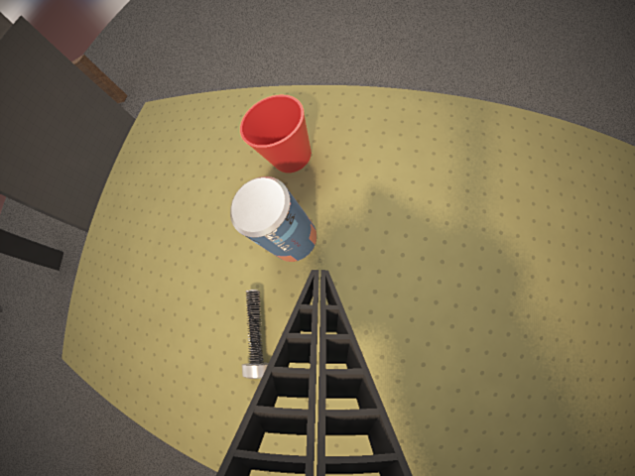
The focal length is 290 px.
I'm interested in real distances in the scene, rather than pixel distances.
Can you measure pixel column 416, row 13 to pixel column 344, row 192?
Approximately 1769mm.
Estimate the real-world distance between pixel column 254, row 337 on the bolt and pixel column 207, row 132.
Approximately 381mm.
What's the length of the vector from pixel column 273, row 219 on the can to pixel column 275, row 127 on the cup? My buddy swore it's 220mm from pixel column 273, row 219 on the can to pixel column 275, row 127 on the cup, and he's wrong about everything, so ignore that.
Approximately 204mm.
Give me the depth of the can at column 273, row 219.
Approximately 276mm.
